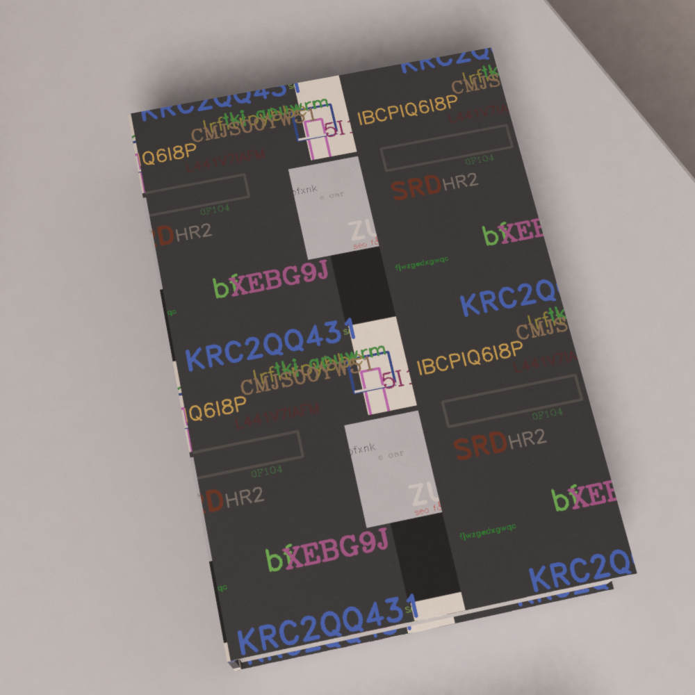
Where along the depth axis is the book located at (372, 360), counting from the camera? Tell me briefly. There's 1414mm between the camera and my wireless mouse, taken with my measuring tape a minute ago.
Around 403mm.
